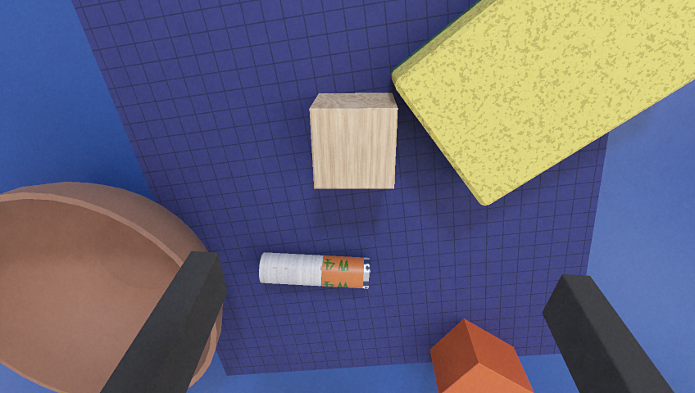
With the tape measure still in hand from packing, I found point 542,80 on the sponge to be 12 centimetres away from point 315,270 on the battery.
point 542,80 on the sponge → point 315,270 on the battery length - 12 centimetres
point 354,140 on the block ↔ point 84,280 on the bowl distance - 16.5 centimetres
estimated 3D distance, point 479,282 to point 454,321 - 2.8 centimetres
